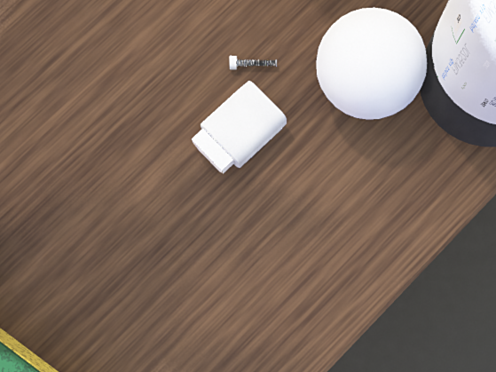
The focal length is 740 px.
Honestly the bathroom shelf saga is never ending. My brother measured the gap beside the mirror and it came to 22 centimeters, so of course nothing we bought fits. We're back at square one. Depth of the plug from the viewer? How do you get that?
Real span ≈ 4.4 cm
Edge pixels: (207, 157), (269, 100)
Span in the image = √((269 - 207)² + (157 - 100)²) = 84 px
Depth = focal length · real span / span in the image = 740 · 4.4 / 84 = 38.8 cm
